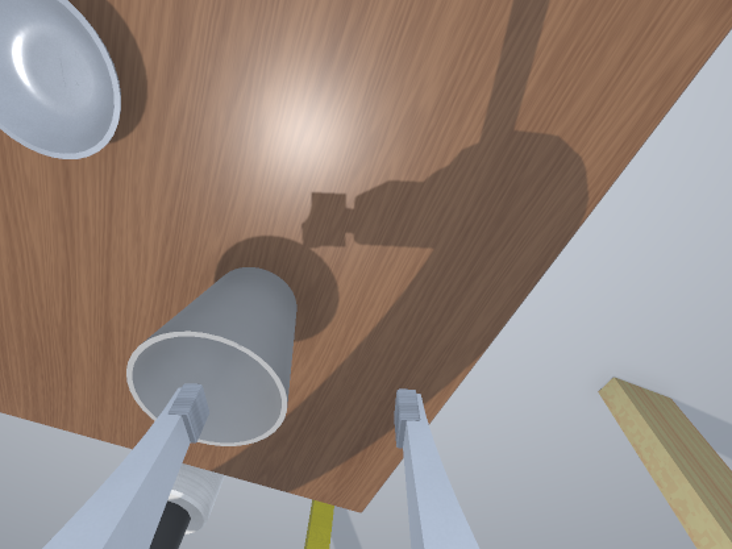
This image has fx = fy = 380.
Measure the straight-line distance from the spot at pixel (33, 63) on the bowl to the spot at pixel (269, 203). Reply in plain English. About 13.7 centimetres, straight-line.
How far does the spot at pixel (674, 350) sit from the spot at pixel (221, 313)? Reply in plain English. Close to 134.5 centimetres.
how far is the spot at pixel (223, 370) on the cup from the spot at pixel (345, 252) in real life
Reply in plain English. Just about 11.5 centimetres.
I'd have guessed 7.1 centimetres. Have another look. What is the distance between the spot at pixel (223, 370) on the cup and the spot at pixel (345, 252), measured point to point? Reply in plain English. My estimate is 11.5 centimetres.
